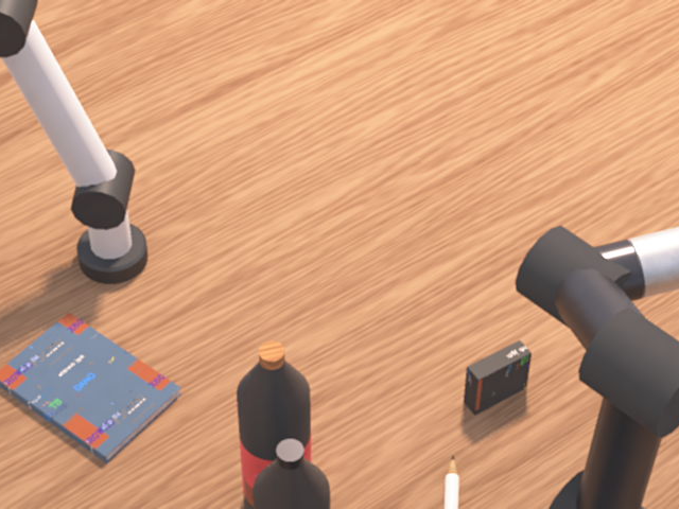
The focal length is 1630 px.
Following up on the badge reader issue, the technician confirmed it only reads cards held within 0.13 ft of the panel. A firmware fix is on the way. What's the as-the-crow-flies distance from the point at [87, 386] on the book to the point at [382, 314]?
~1.4 ft.
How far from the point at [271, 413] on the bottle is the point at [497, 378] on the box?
~1.3 ft.
